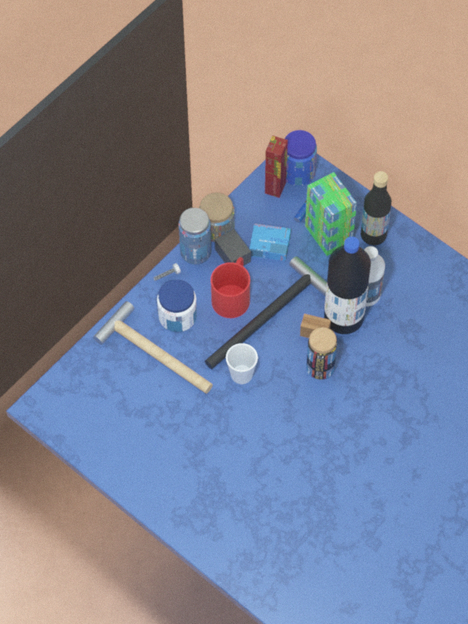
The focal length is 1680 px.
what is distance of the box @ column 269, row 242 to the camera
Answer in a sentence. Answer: I'd say 3.75 metres.
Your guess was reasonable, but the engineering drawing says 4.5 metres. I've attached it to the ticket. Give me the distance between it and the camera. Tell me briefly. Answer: Using the given value, 4.5 metres.
